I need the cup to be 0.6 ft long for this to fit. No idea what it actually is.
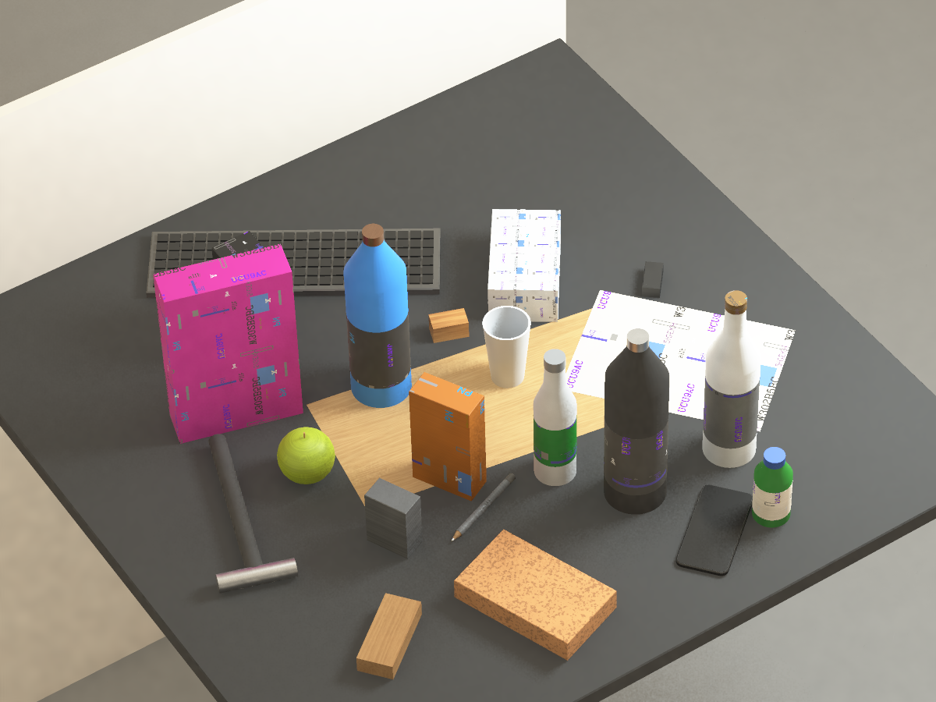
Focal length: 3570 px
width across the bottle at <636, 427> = 0.3 ft
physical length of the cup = 0.4 ft
